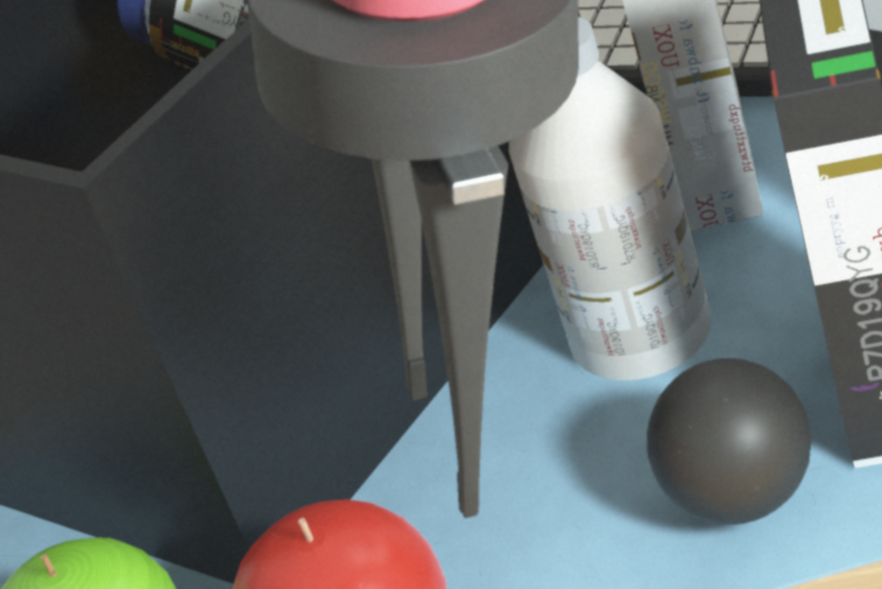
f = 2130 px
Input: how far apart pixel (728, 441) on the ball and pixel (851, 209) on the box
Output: 105 mm
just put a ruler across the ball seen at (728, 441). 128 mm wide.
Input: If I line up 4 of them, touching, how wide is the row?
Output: 512 mm
